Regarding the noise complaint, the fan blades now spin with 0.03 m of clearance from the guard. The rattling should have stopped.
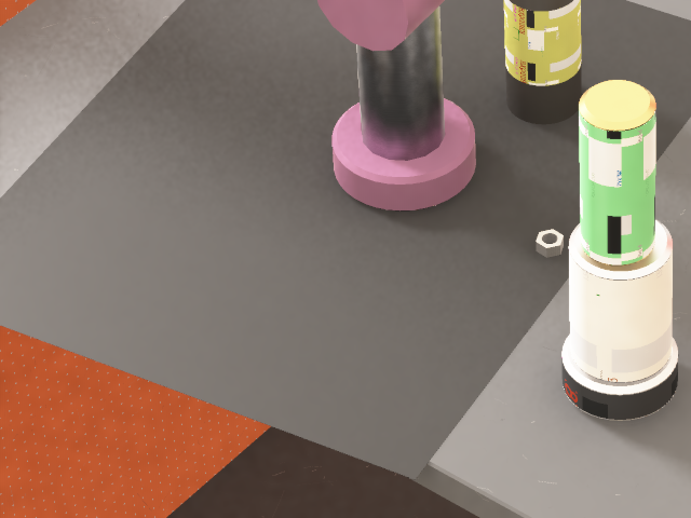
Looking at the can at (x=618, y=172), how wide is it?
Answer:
The can at (x=618, y=172): about 0.05 m.
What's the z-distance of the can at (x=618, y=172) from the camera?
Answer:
2.68 m from the camera.
